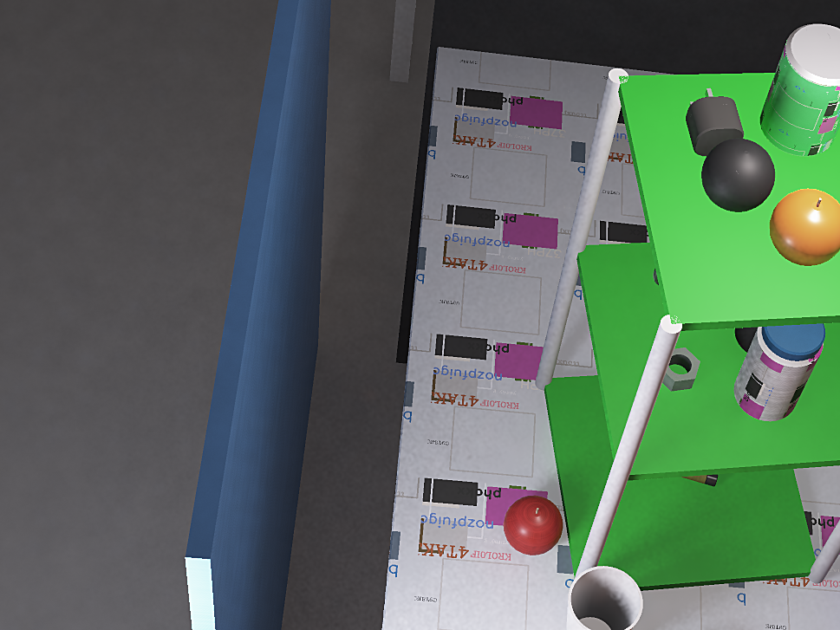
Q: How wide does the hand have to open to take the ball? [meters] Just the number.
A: 0.06
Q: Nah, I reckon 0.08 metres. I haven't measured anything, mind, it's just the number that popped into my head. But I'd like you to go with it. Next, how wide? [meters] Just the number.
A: 0.06
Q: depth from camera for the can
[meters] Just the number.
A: 1.55
